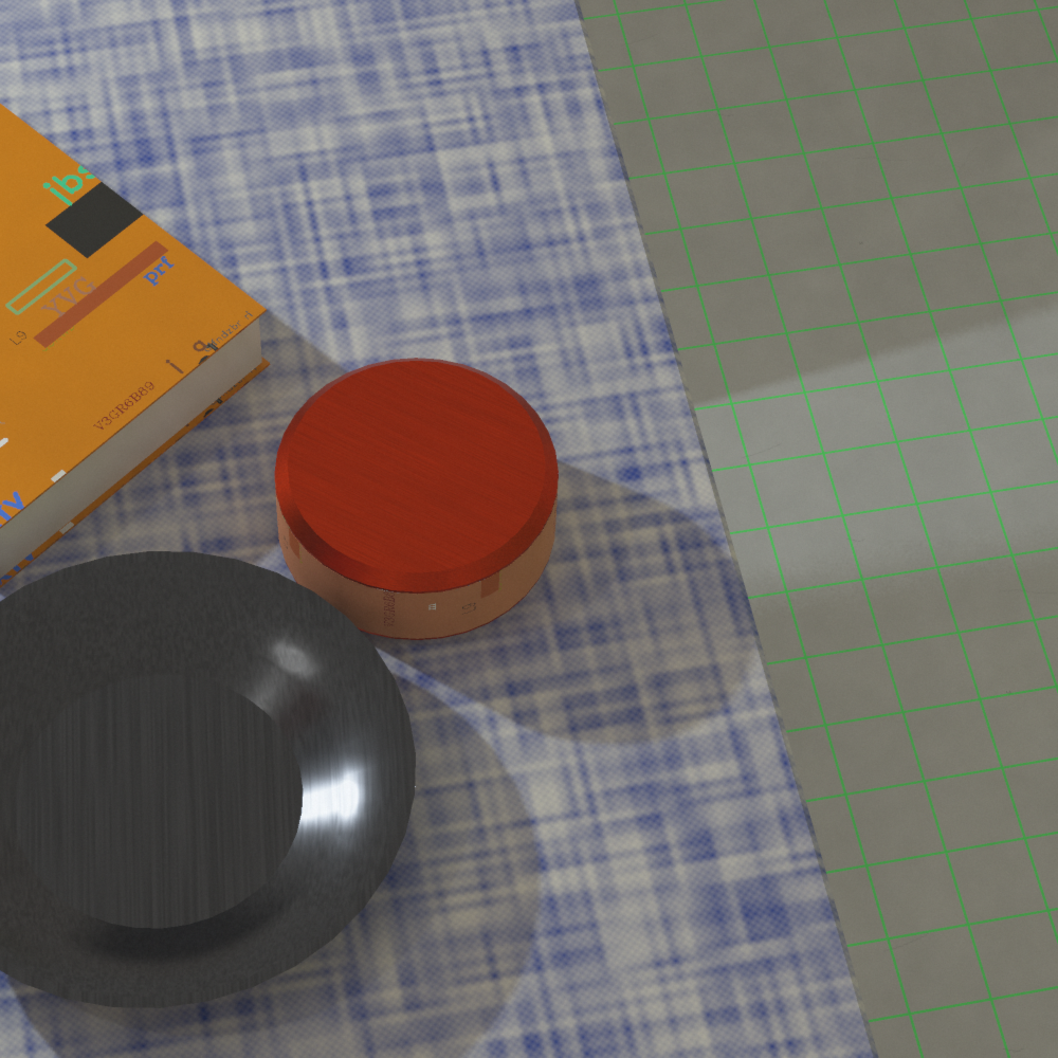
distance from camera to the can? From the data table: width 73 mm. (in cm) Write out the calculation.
Physical size = 7.3 cm (your figure)
Edge pixels: (276, 498), (557, 498)
Apparent size = 557 - 276 = 281 px
Focal length: about 3330 px
Depth = focal length * physical size / apparent size = 3330 * 7.3 / 281 = 86.5 cm
